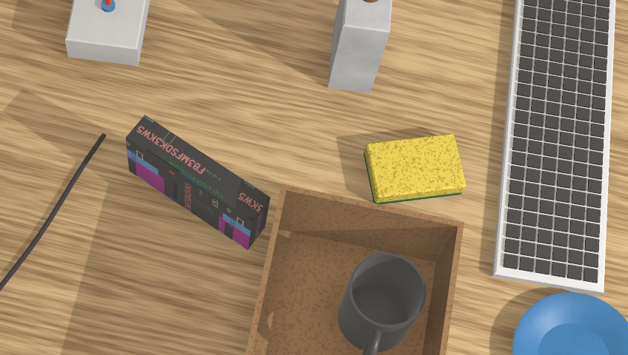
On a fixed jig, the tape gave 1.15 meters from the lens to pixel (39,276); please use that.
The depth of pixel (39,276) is 1.15 meters.
